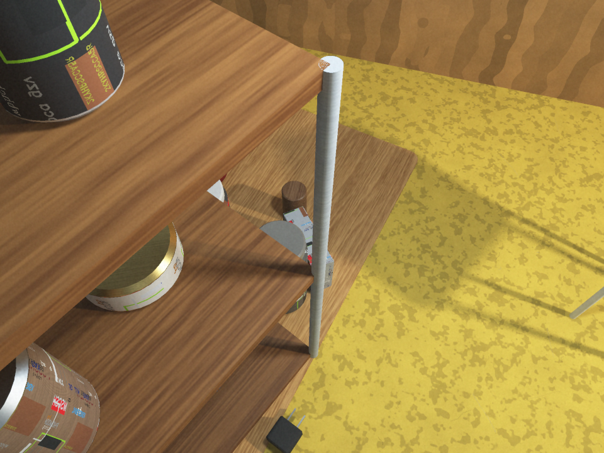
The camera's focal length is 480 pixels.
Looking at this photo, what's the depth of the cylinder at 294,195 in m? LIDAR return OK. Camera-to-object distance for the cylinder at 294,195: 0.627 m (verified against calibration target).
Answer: 0.627 m
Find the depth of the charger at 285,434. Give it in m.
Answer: 0.507 m
